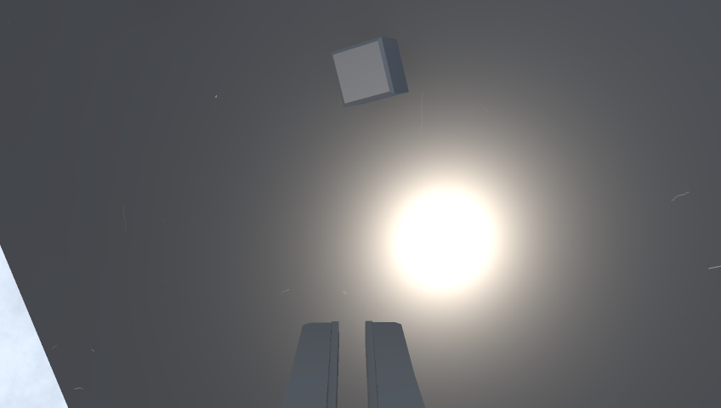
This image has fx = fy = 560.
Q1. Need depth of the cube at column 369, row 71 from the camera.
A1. About 20.1 cm

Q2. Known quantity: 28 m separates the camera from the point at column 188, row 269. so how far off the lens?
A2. 28 m can't be right. It looks like about 27.9 cm.

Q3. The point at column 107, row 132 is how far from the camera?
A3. About 27.9 cm

